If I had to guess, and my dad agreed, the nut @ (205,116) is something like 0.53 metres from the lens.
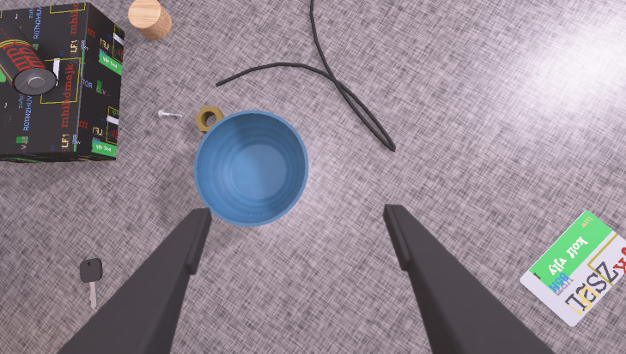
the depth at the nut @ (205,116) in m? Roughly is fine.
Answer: The depth is 0.3 metres.
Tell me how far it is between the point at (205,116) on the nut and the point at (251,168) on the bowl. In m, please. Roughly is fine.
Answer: Straight line: 0.07 metres.
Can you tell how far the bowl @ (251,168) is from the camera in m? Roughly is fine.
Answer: 0.29 metres.
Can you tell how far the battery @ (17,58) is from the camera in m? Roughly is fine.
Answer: Looks like 0.23 metres.
